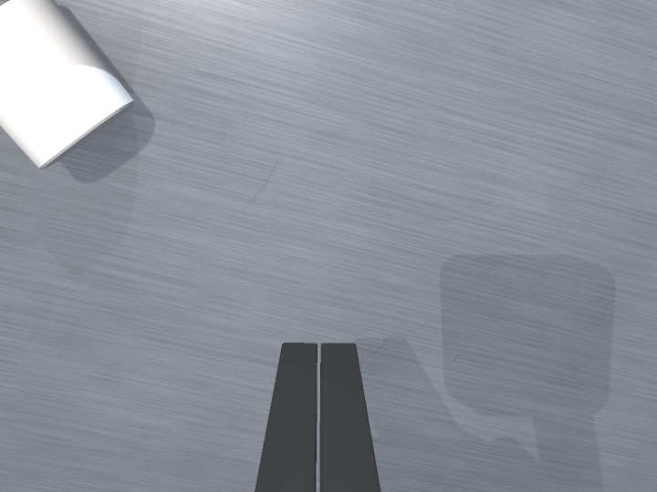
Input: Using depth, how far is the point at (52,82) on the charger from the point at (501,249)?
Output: 5.5 in
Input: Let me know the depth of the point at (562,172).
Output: 6.7 in
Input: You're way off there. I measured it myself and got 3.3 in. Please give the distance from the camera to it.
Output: 3.3 in
